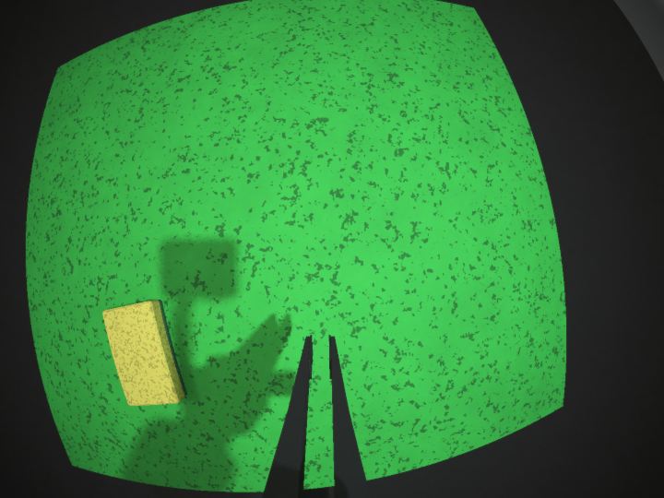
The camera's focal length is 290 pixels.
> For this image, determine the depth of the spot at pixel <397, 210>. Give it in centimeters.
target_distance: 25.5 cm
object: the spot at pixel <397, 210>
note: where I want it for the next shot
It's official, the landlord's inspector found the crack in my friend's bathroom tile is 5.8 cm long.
29.2 cm
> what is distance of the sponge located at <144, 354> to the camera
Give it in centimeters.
23.5 cm
